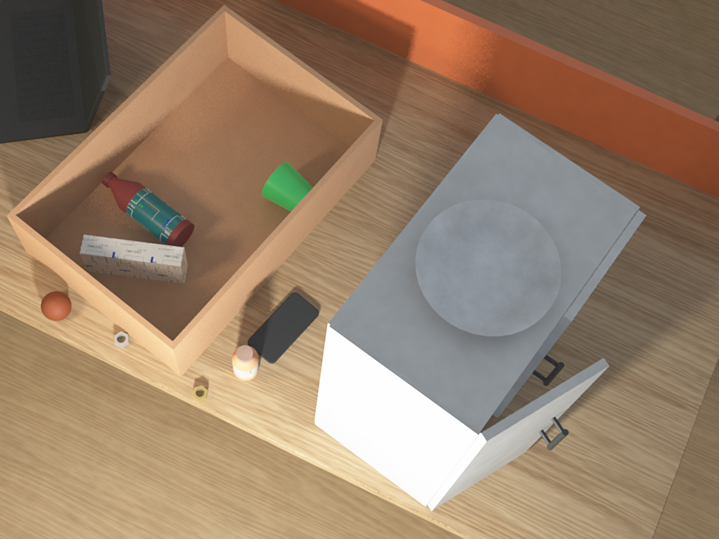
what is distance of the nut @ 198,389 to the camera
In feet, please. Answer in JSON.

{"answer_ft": 6.8}

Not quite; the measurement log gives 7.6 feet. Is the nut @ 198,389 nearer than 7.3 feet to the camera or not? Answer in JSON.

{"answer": false}

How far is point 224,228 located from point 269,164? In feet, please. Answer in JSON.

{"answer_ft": 0.6}

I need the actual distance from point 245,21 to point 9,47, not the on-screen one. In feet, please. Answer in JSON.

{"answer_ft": 1.9}

